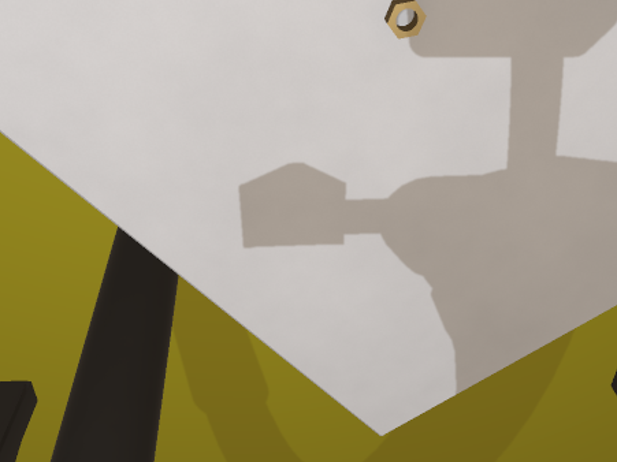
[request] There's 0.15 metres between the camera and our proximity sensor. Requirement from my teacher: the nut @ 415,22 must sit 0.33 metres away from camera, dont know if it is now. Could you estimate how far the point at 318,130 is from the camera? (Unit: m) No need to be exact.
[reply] 0.27
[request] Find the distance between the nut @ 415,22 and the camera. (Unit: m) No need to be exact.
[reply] 0.24
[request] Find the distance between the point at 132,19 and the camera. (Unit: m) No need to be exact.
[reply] 0.24
